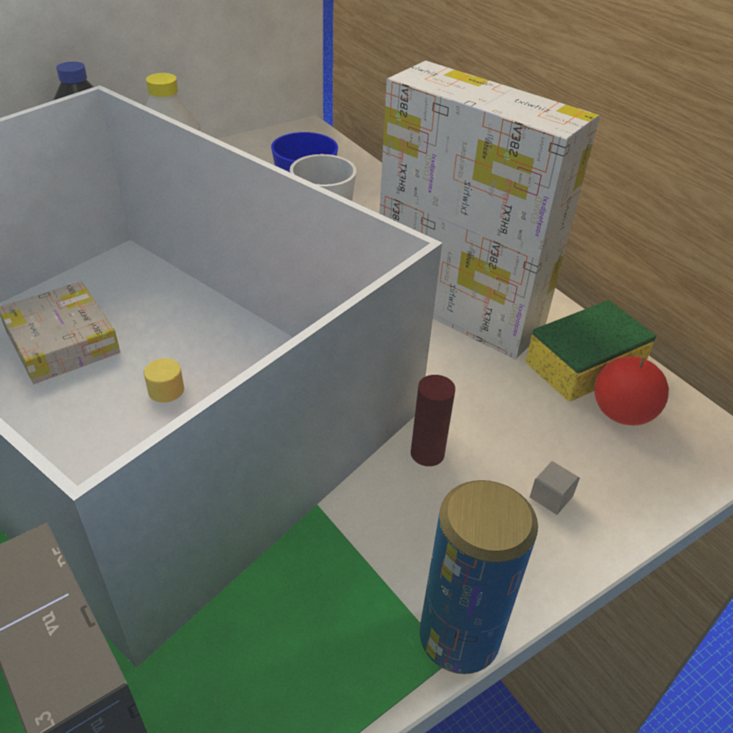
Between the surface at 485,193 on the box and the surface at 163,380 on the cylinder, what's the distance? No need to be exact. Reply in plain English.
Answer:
approx 31 cm
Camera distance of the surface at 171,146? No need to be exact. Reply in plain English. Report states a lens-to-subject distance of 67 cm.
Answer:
I'll go with the given 67 cm.
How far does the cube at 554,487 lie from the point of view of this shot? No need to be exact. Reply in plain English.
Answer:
The depth is 55 cm.
